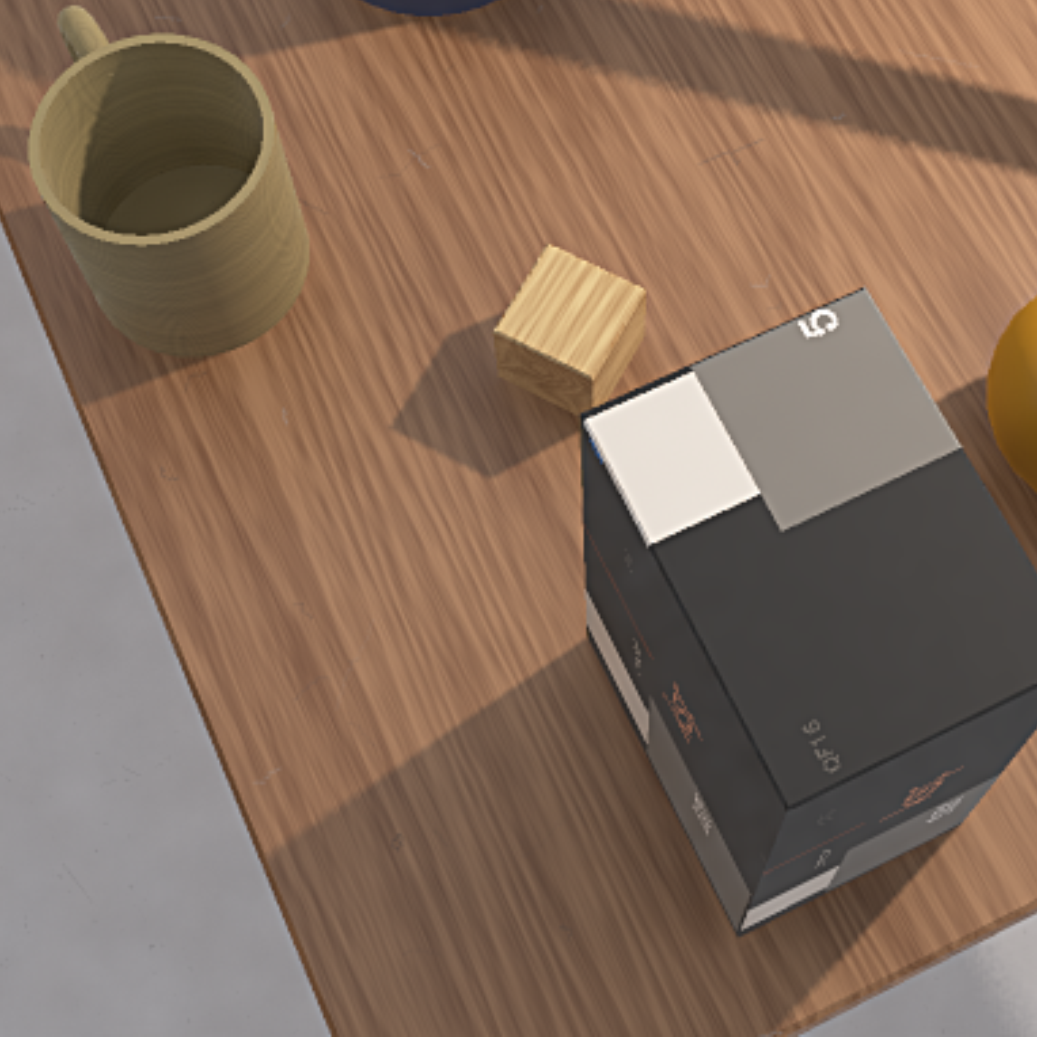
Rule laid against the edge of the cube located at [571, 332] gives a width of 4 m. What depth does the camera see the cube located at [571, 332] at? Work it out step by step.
4 m can't be right, so I'll go by the picture.
Physical size ≈ 4.0 cm
Opposite edges: (511, 303), (628, 361)
Size in pixels = √((628 - 511)² + (361 - 303)²) = 131 px
Focal length ≈ 1990 px
Distance = focal length × physical size / size in pixels = 1990 × 4.0 / 131 = 60.8 cm
